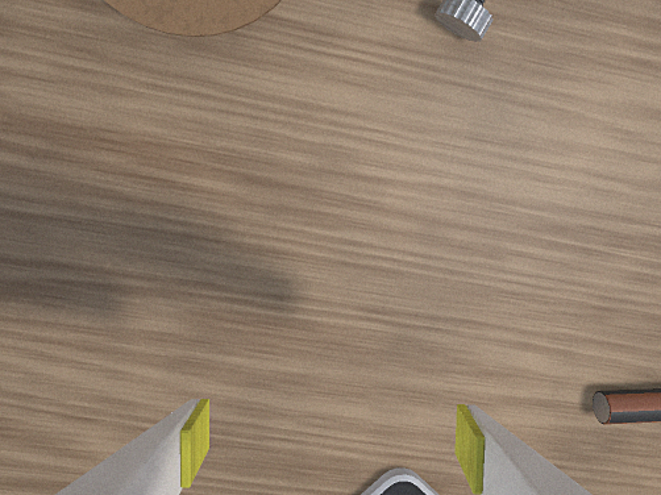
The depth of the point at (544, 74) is 0.22m.
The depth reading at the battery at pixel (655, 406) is 0.243m.
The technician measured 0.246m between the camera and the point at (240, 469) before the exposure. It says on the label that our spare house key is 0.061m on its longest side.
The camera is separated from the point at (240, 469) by 0.246m.
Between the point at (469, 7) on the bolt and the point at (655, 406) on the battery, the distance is 0.183m.
